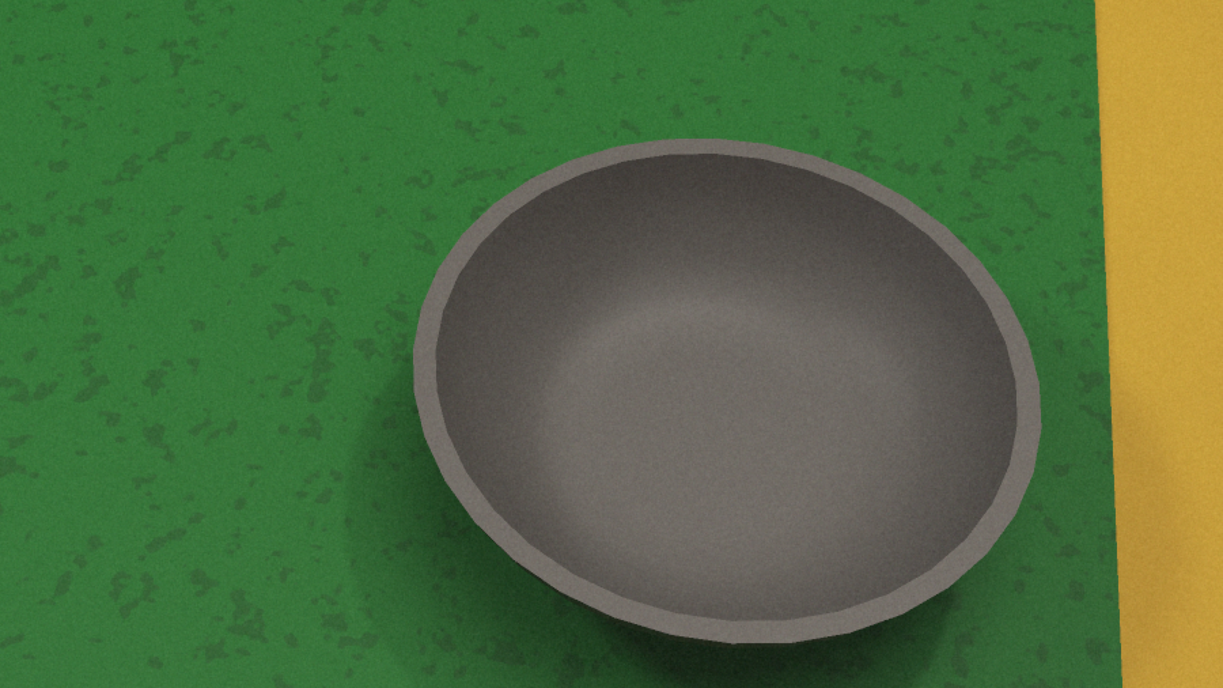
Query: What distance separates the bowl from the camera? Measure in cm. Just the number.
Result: 28
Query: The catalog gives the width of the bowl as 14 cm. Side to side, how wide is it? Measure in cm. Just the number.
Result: 14
